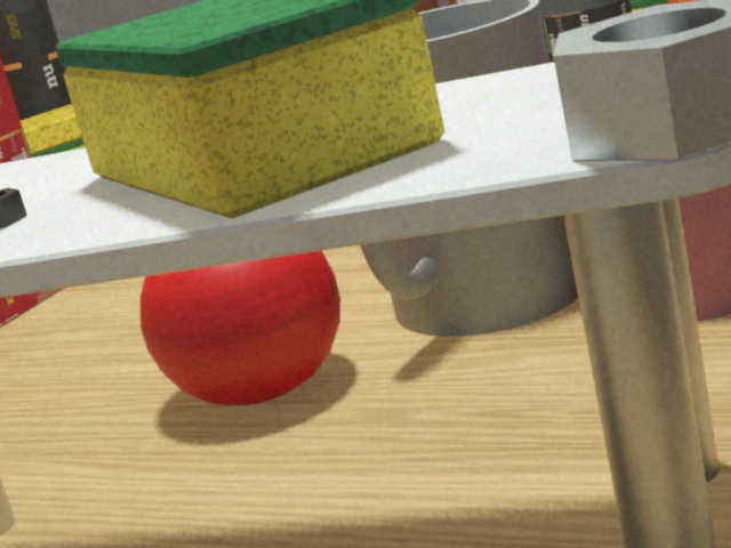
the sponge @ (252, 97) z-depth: 25.3 centimeters
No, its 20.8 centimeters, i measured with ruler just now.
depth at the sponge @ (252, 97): 20.8 centimeters
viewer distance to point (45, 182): 27.8 centimeters
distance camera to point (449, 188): 19.9 centimeters
